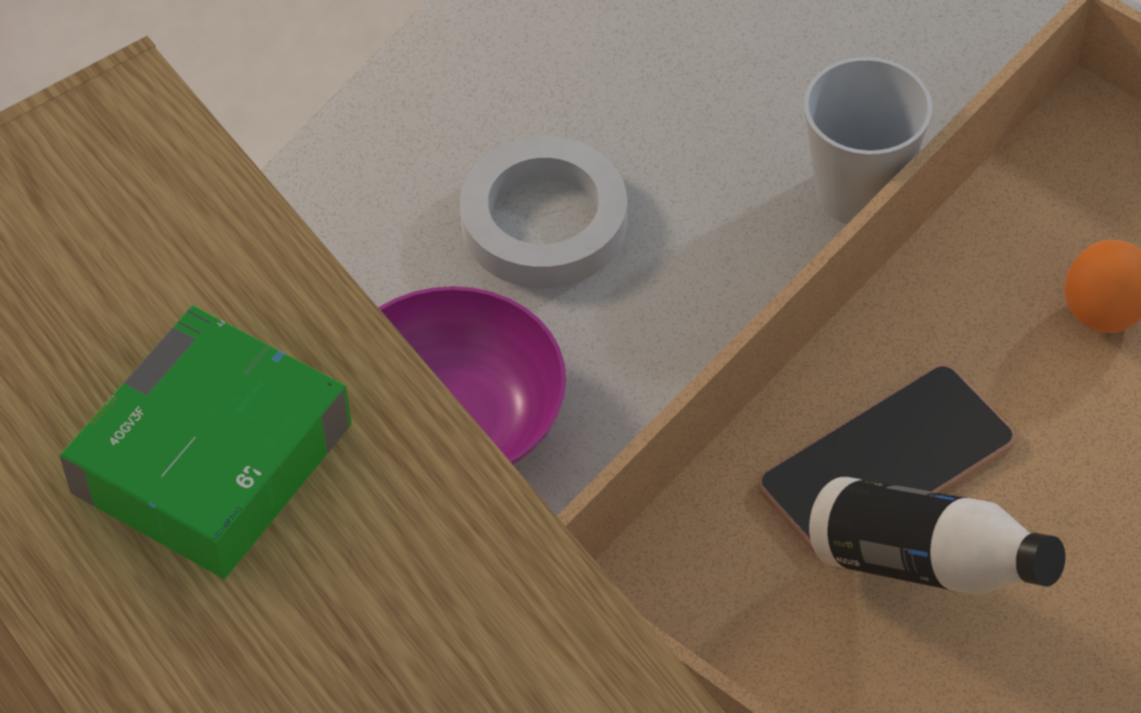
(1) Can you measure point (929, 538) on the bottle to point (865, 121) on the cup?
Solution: 38.3 cm
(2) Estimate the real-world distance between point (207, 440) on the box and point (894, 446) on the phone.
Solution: 85.9 cm
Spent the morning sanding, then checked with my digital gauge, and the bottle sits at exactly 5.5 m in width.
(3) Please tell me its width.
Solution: It looks closer to 5.5 cm, so I'd double-check that 5.5 m.
